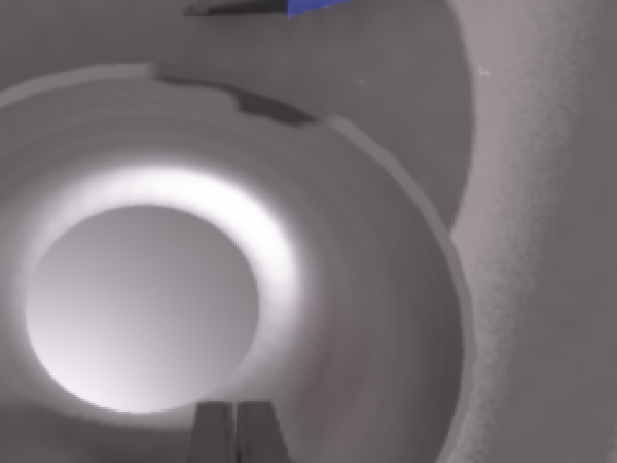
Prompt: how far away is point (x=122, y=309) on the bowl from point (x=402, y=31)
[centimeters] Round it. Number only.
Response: 11

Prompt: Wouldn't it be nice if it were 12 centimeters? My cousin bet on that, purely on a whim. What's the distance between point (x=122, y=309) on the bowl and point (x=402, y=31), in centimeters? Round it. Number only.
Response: 11

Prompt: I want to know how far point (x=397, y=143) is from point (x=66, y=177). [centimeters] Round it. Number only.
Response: 9

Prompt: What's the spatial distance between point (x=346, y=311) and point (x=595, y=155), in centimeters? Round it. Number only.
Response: 9

